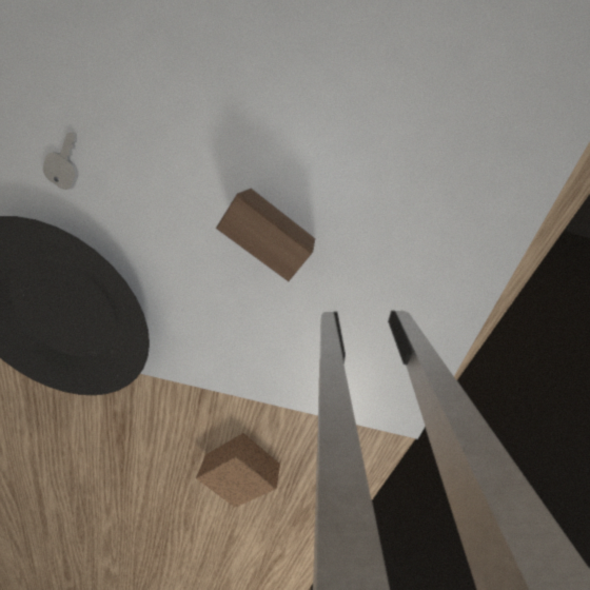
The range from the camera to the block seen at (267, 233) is 0.18 meters.
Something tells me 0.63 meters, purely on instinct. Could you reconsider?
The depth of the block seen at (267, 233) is 0.18 meters.
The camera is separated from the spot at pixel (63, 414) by 0.33 meters.
